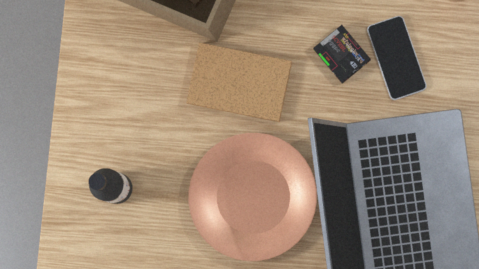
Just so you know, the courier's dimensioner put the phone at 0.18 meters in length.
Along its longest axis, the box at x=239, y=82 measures 0.21 meters.
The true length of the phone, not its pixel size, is 0.18 meters.
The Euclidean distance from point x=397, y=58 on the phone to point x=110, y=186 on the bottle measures 0.71 meters.
